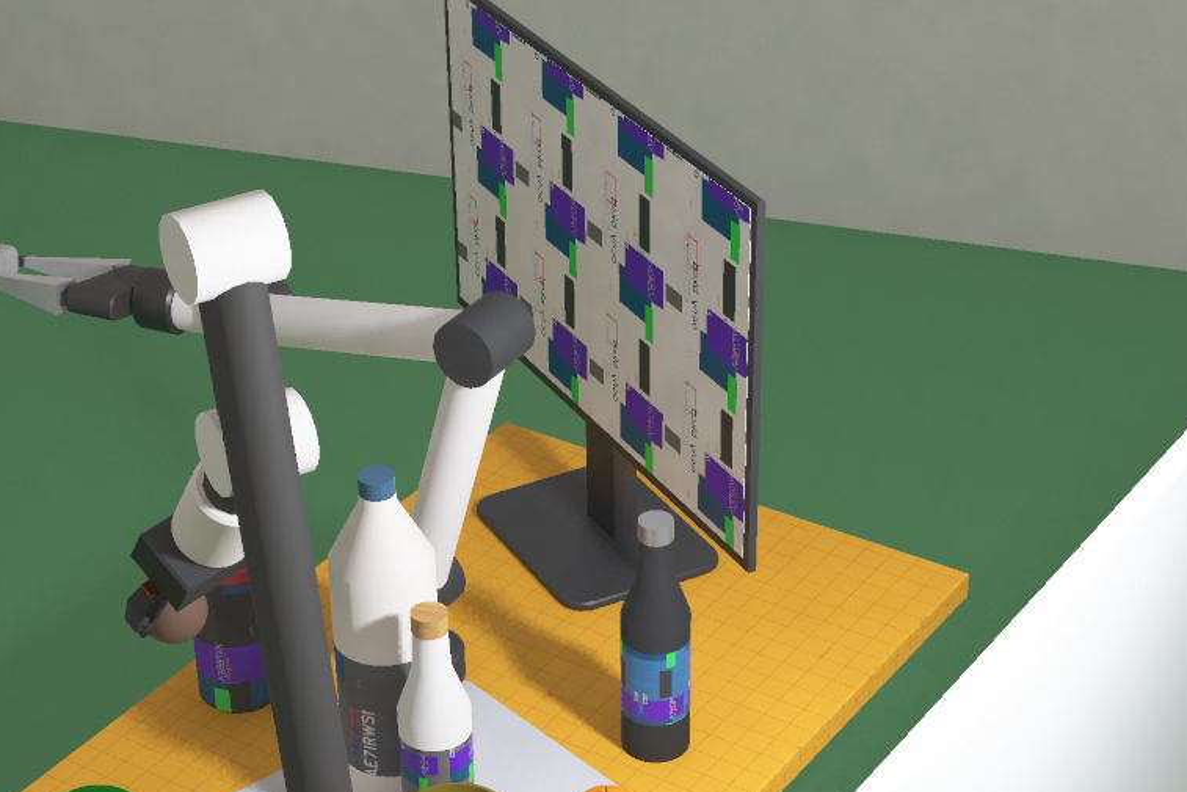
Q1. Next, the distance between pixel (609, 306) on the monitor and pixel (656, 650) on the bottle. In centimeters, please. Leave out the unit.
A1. 36

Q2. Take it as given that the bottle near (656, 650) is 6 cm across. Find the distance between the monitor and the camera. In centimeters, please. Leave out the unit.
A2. 254

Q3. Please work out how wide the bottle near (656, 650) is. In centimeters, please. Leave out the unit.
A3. 6

